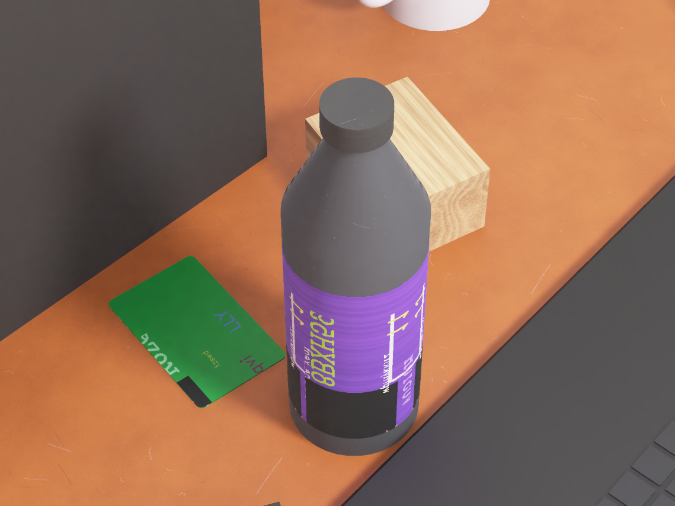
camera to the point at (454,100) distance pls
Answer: 92.1 cm
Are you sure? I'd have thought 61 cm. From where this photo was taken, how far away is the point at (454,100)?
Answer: 92.1 cm
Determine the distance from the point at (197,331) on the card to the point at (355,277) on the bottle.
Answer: 17.4 cm
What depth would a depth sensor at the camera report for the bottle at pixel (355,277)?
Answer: 65.8 cm
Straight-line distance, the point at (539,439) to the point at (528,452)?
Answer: 0.9 cm
